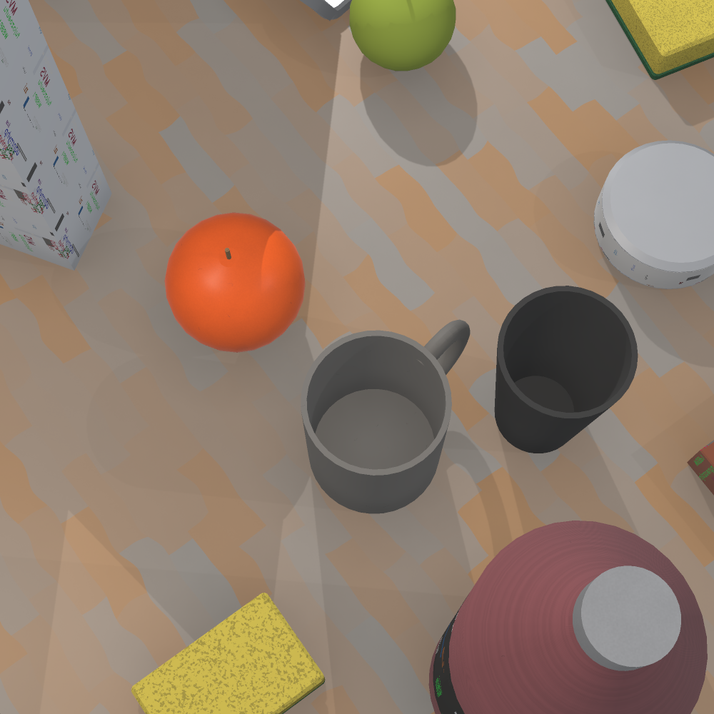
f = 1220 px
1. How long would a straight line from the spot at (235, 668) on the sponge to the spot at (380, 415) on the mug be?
Roughly 164 mm
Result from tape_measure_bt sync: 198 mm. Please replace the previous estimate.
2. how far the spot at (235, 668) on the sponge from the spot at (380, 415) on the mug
198 mm
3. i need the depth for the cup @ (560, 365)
Roughly 836 mm
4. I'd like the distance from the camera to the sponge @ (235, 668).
Roughly 771 mm
